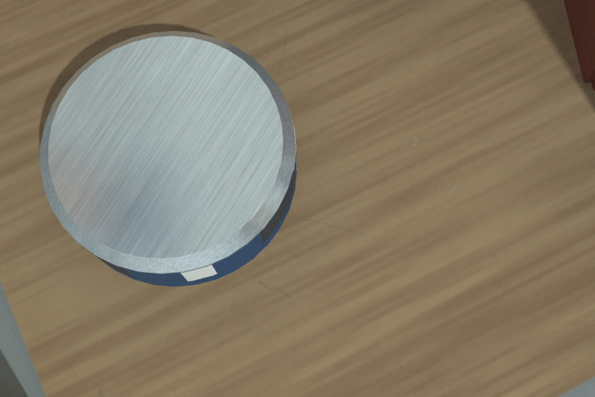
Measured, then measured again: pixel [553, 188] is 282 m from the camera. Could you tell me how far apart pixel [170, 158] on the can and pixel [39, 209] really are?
My estimate is 65 mm.
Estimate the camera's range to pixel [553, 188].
About 282 mm, going by the photo. Is 282 m a typo?
